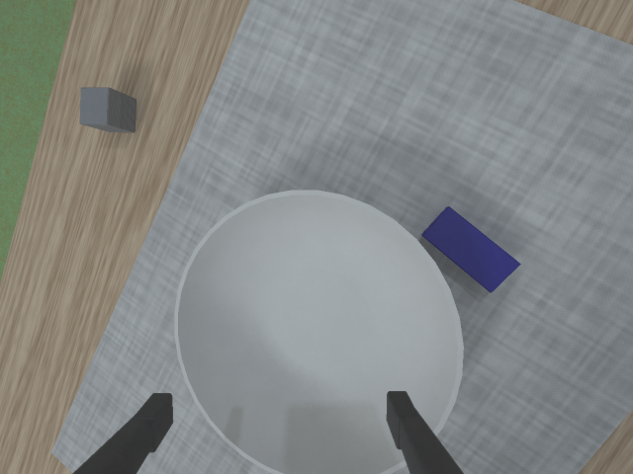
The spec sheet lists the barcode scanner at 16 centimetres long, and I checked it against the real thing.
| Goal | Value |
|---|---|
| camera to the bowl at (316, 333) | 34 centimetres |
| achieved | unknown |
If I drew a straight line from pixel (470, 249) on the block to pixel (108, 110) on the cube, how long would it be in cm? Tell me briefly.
Estimated: 28.2 centimeters.

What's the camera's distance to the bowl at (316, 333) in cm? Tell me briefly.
The bowl at (316, 333) sits about 25.2 centimeters away.

